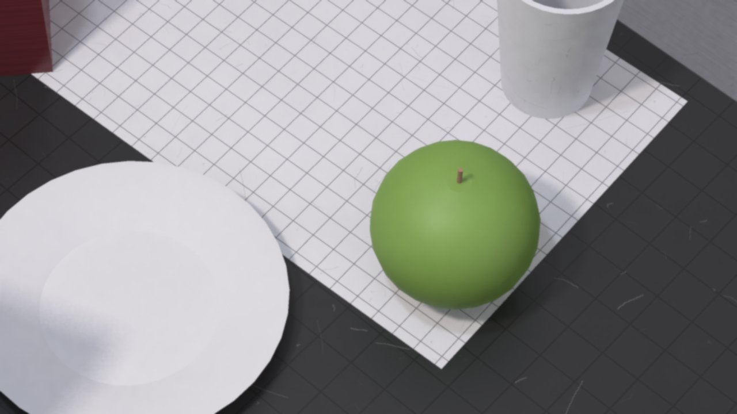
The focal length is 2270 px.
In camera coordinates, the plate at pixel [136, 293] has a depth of 45 inches.
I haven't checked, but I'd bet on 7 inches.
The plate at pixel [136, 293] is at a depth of 45 inches.
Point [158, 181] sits 46 inches from the camera.
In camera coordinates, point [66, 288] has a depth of 45 inches.
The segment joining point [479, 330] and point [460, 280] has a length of 2 inches.
